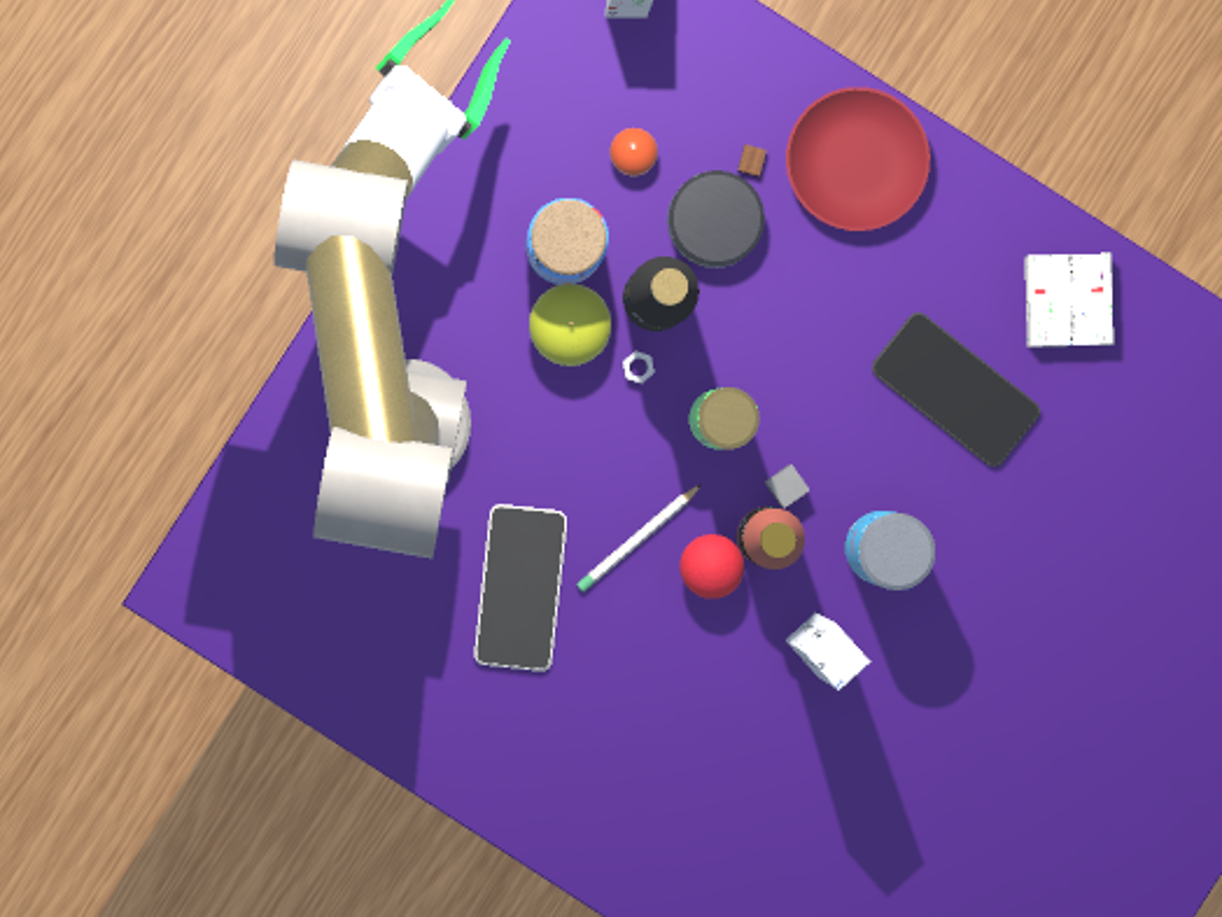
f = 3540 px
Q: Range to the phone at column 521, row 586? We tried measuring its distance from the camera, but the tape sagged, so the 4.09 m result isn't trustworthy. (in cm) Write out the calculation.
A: True size ≈ 6.7 cm
Edge pixels: (484, 583), (558, 592)
Size in pixels = sqrt((558 - 484)^2 + (592 - 583)^2) = 75 px
Depth = focal length * true size / size in pixels = 3540 * 6.7 / 75 = 316.2 cm
